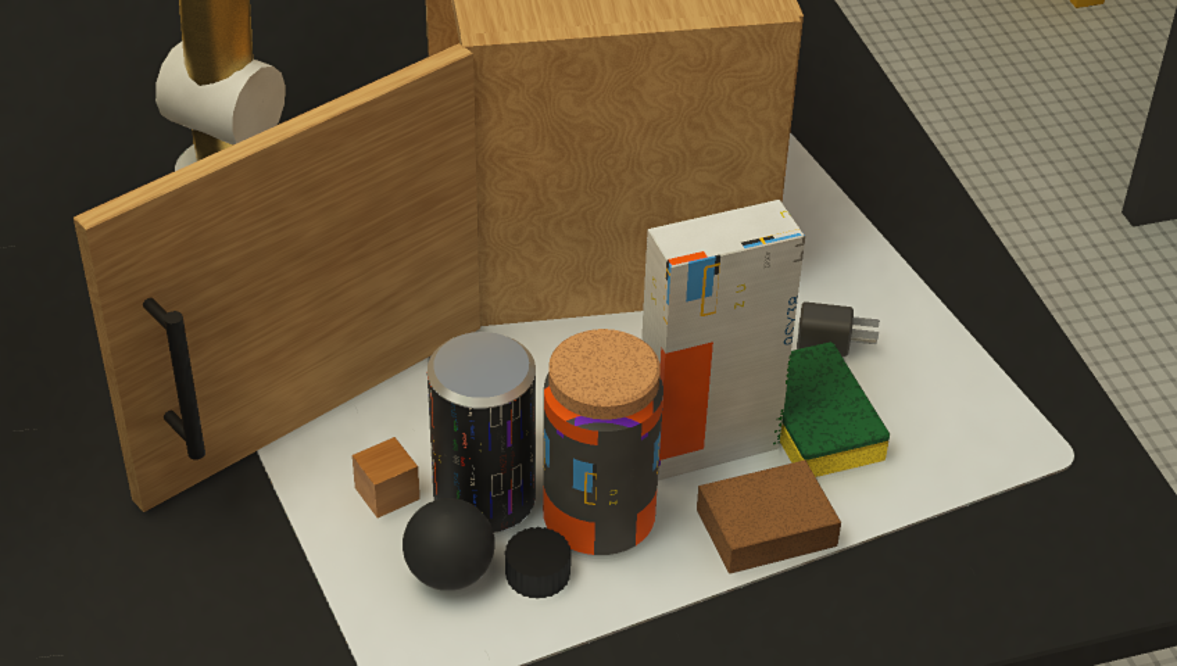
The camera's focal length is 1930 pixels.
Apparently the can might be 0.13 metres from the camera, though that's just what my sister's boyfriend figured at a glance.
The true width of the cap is 0.04 metres.
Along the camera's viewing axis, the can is 1.16 metres out.
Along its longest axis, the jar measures 0.15 metres.
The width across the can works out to 0.06 metres.
